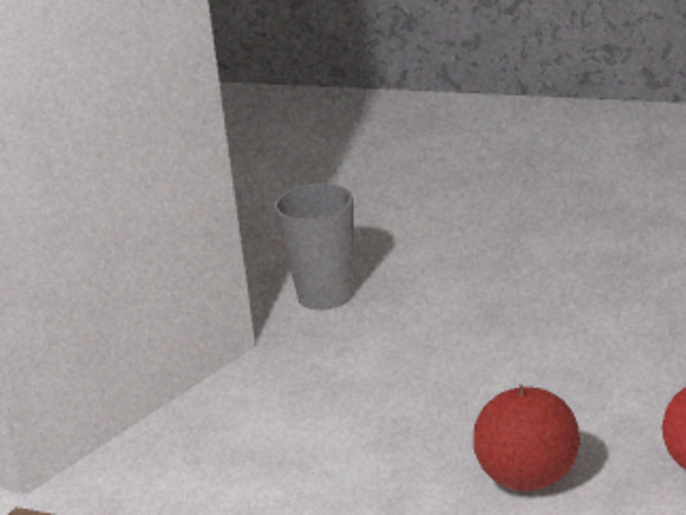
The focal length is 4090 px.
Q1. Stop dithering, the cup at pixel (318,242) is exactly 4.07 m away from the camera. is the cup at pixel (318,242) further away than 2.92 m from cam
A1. yes

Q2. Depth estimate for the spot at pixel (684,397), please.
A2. 3.72 m

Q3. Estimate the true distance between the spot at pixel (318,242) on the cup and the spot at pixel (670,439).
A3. 0.51 m

